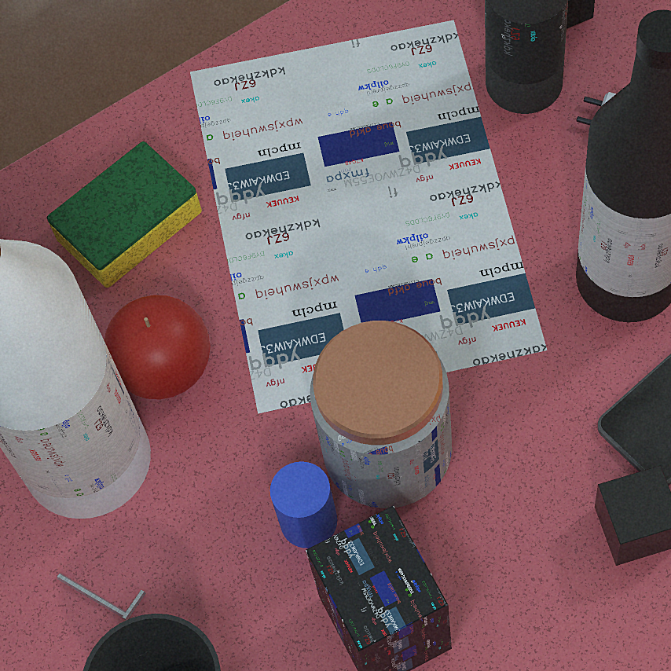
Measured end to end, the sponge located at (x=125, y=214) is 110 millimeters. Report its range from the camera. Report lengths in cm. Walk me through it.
Physical size ≈ 11.0 cm (given)
Edge pixels: (73, 255), (176, 171)
Size in the image = √((176 - 73)² + (255 - 171)²) = 133 px
Focal length ≈ 1740 px
Distance from the camera = focal length × physical size / size in the image = 1740 × 11.0 / 133 = 143.9 cm
